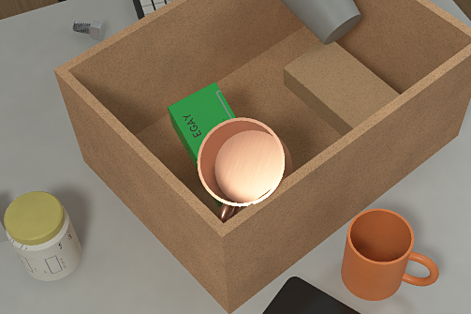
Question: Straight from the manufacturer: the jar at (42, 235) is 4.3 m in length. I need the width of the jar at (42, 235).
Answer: 2.7 inches

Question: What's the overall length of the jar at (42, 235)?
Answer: I think there's been a mix-up: it looks like 4.3 inches, not 4.3 m.

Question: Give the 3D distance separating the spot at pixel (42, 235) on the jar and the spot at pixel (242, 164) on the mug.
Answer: 9.1 inches

